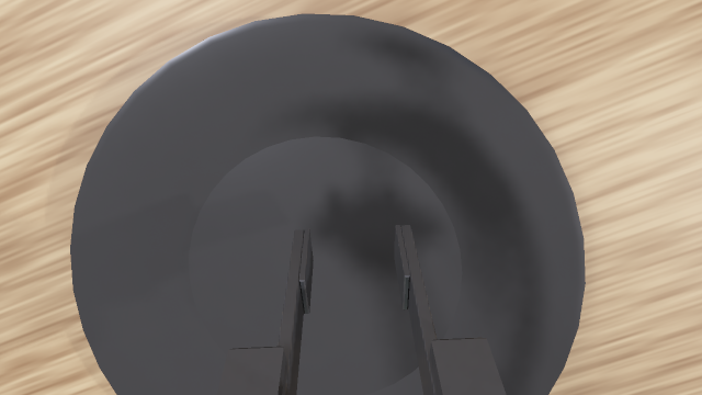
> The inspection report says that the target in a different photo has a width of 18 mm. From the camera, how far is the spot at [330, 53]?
173 mm
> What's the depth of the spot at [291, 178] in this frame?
194 mm
